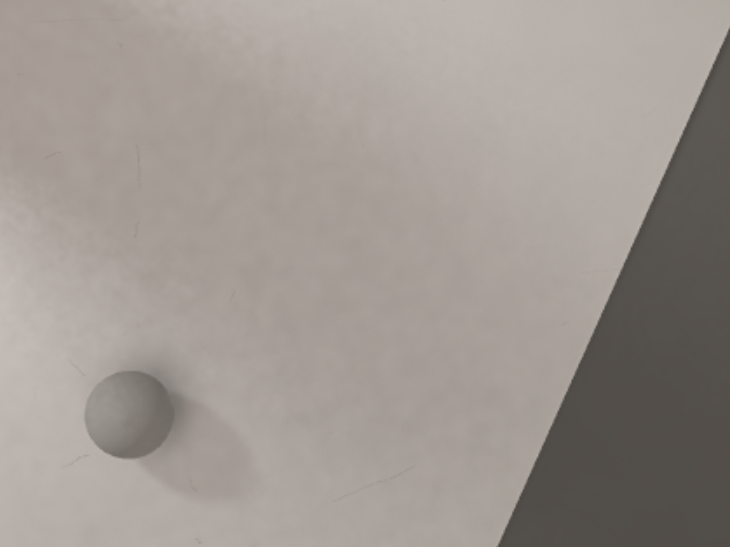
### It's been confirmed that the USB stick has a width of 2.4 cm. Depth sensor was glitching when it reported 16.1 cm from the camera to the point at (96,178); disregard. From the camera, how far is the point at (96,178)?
34.4 cm

